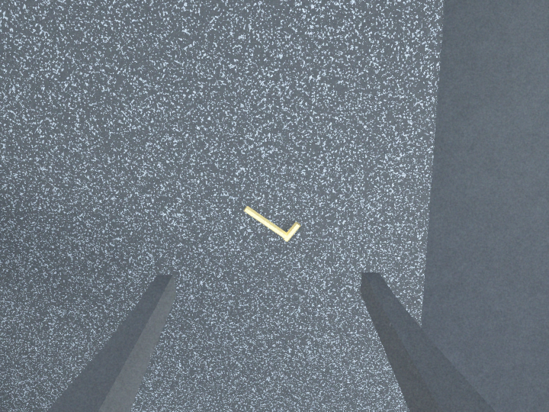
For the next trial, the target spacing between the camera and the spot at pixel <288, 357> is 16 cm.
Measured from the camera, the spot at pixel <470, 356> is 127 cm away.
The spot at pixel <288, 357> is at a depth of 39.8 cm.
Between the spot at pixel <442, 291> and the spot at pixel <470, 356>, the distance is 32.1 cm.
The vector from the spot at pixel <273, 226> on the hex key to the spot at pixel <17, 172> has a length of 25 cm.
